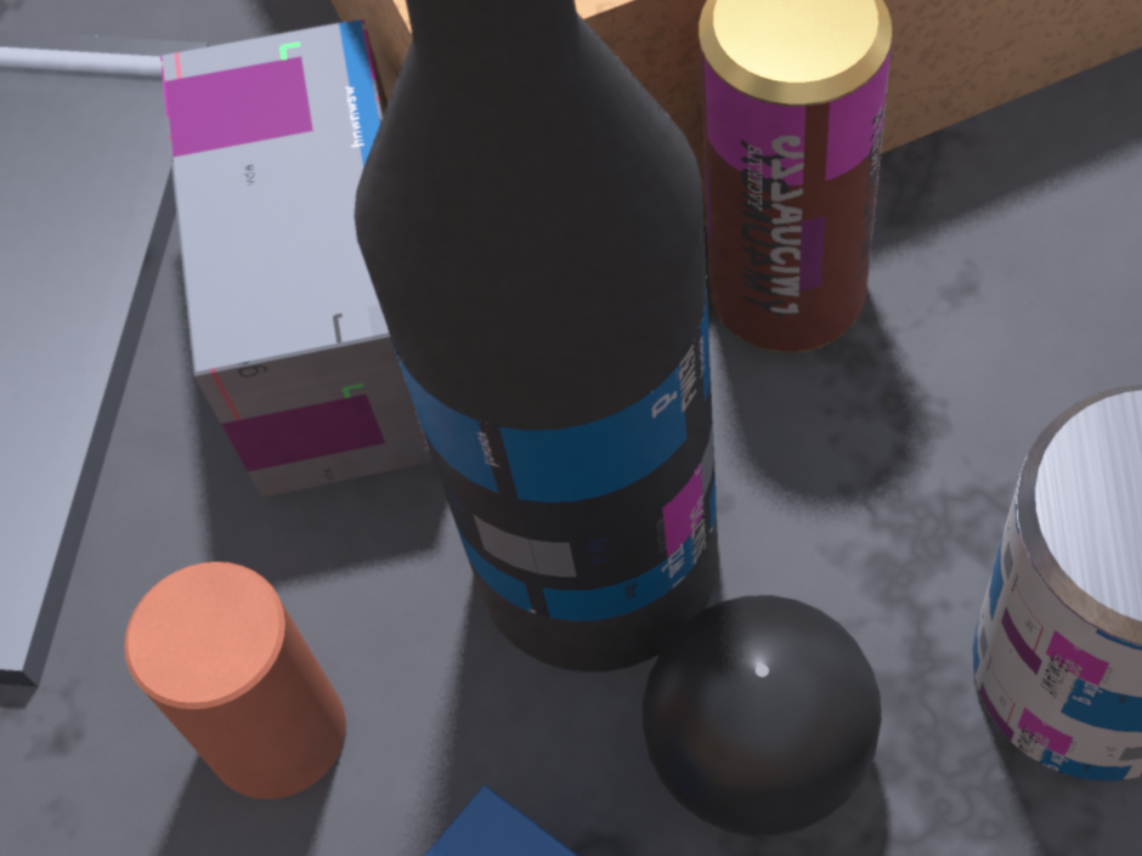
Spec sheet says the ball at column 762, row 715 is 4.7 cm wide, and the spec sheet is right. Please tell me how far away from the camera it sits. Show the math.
Real size = 4.7 cm (from the question)
Edge pixels: (643, 715), (881, 715)
Apparent size = 881 − 643 = 238 px
Focal length ≈ 1730 px
Depth = focal length × real size ÷ apparent size = 1730 × 4.7 ÷ 238 = 34.2 cm
